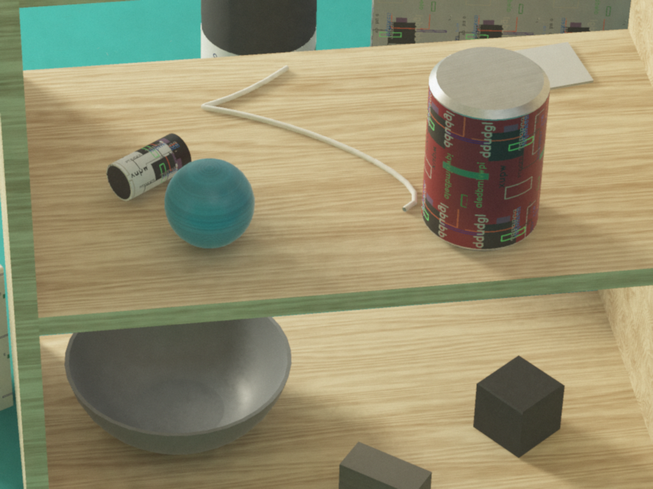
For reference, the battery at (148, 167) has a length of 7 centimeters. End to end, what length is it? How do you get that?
Physical span = 7.0 cm (from the question)
So the length is 7.0 cm.
